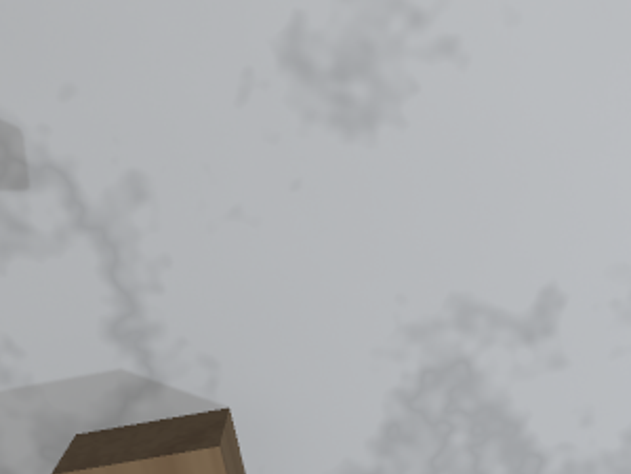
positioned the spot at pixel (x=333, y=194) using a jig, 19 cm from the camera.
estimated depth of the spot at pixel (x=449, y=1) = 18 cm.
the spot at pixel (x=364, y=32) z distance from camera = 18 cm.
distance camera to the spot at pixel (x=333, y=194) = 19 cm.
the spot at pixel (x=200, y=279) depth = 19 cm.
